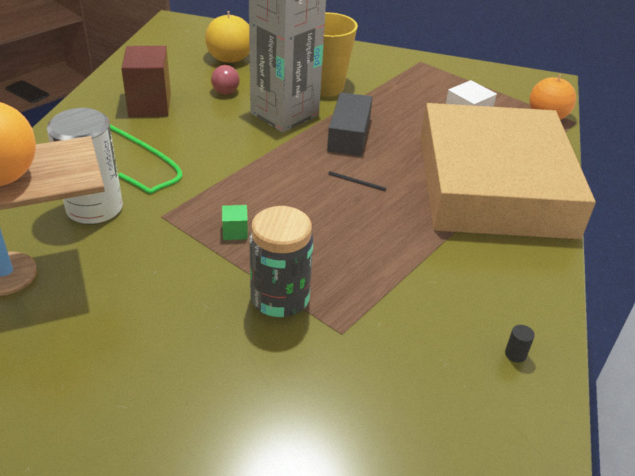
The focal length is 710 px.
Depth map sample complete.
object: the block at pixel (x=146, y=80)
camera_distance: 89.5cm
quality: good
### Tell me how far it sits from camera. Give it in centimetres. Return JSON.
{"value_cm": 89.5}

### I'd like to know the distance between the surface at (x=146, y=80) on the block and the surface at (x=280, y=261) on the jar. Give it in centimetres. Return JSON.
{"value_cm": 40.1}

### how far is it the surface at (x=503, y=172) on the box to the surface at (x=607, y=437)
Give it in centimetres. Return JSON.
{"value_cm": 77.8}

